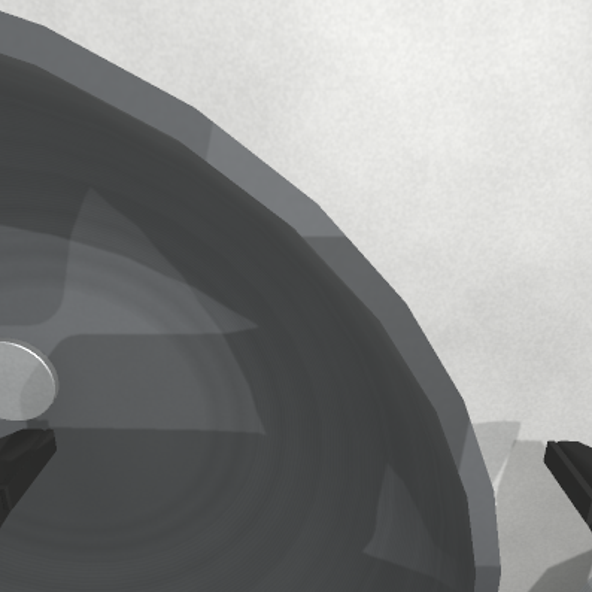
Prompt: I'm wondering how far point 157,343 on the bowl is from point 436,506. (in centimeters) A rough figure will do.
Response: 6

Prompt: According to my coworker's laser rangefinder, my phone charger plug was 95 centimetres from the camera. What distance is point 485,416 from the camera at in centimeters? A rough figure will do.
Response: 11

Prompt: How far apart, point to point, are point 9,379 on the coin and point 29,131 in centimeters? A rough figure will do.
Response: 5

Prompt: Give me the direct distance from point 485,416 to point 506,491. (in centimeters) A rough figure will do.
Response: 2

